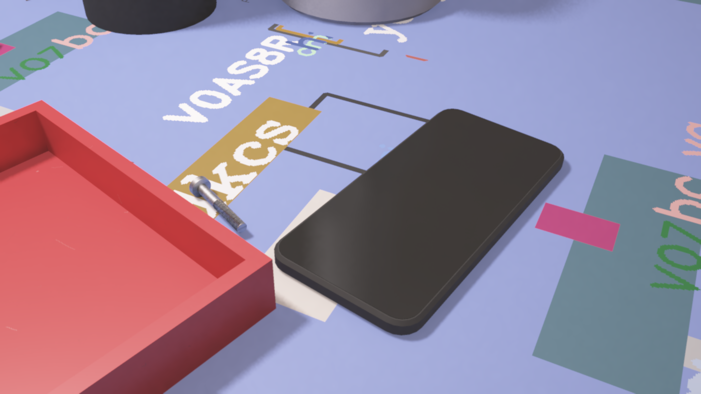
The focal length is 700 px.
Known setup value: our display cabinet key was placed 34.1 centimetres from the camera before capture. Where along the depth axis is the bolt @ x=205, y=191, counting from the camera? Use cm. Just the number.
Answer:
31.2
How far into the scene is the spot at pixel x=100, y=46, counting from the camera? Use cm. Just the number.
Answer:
43.4
